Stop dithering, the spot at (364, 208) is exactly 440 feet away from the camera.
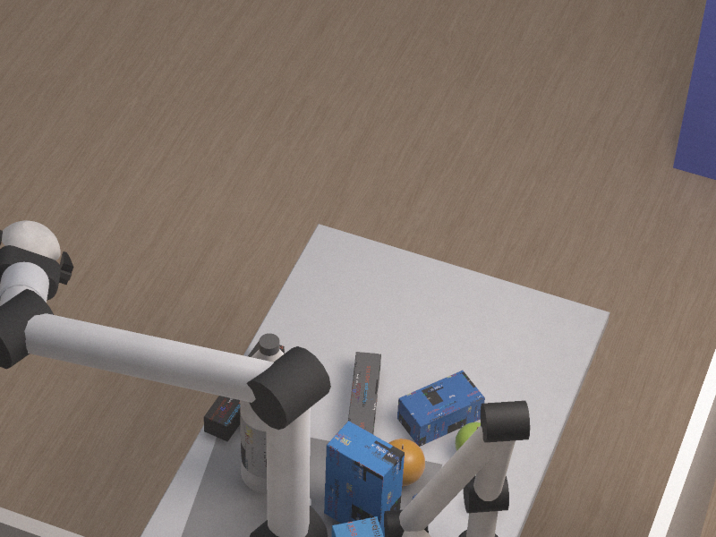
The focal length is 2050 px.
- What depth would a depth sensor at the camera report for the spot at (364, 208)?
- About 14.7 feet, going by the photo. Is 440 feet a typo?
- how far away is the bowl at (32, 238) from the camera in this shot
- About 10 feet
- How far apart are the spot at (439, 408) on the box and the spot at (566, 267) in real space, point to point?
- About 4 feet
